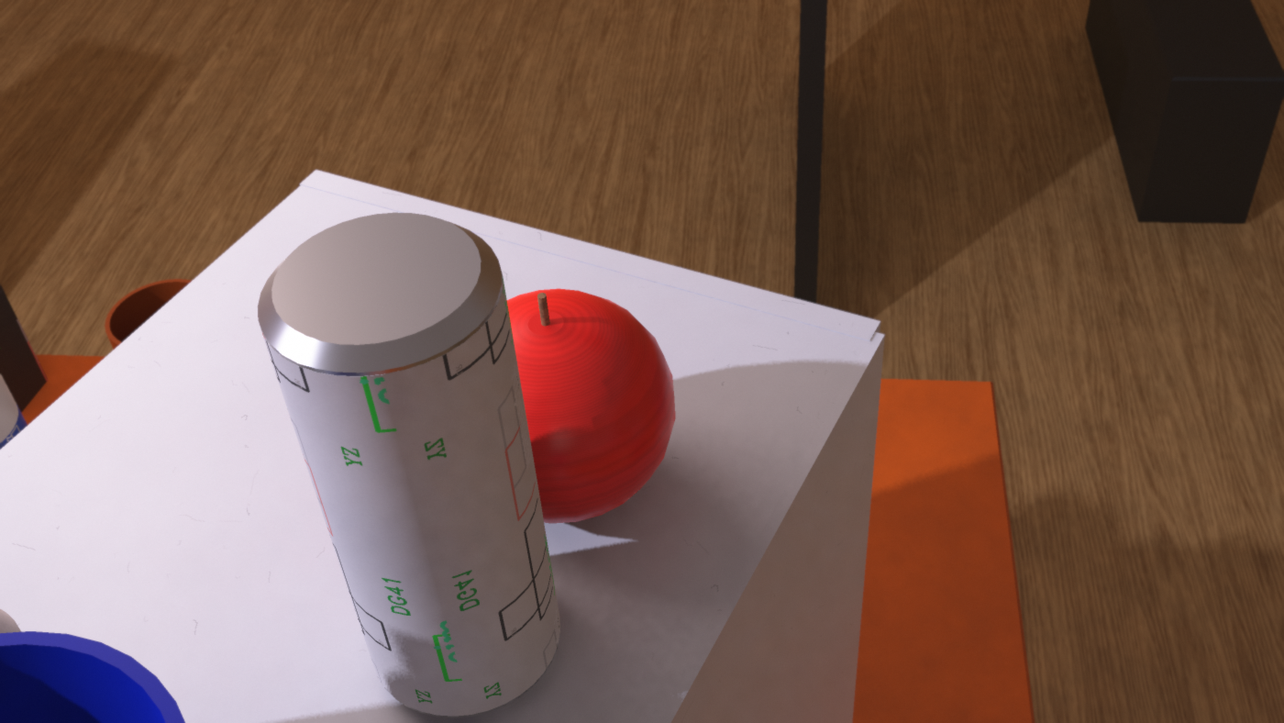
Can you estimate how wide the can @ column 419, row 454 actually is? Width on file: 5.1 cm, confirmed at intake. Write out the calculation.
Actual span = 5.1 cm, as given
No estimate is needed, so the answer is 5.1 cm.
